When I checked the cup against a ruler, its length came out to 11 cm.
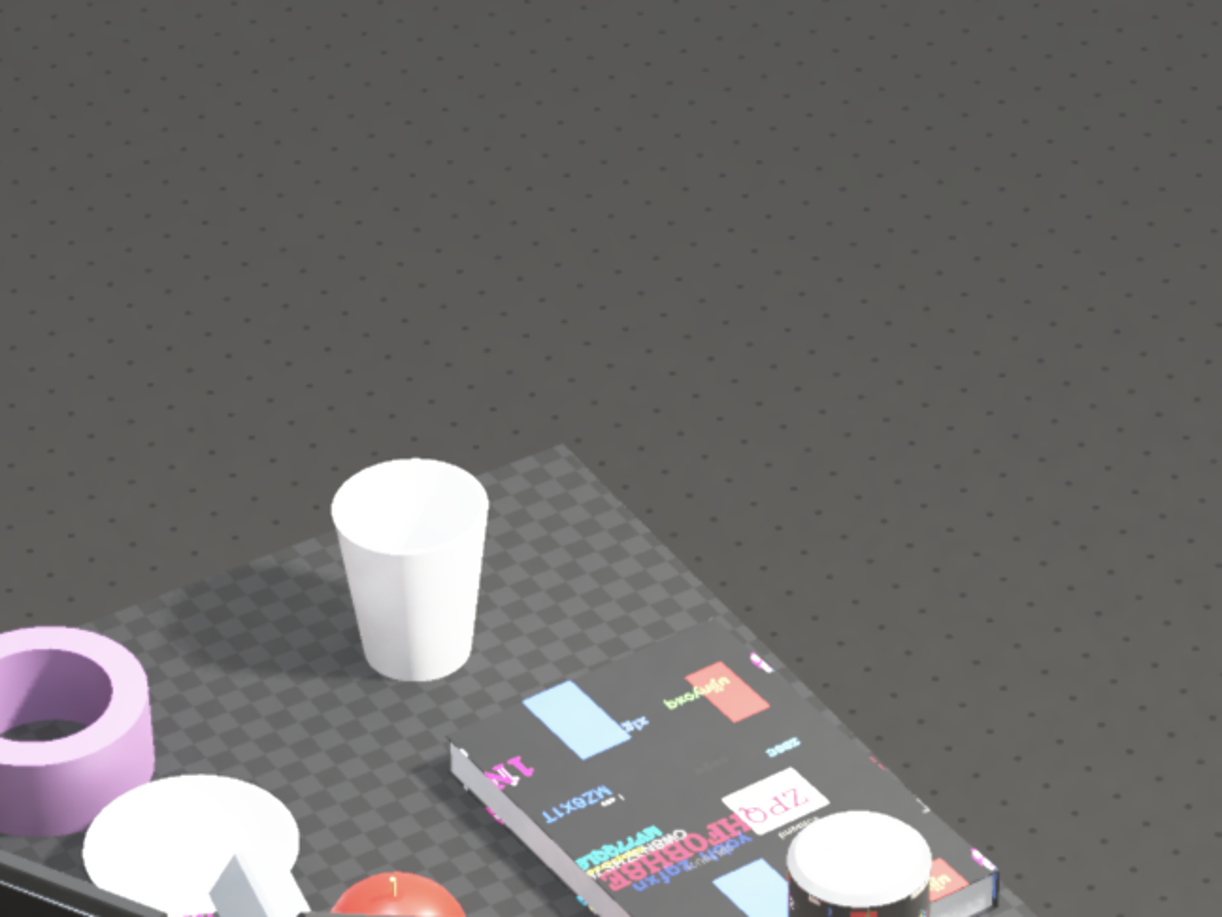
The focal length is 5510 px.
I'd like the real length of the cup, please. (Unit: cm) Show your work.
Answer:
Physical span = 11.0 cm (your figure)
No estimate is needed, so the answer is 11.0 cm.
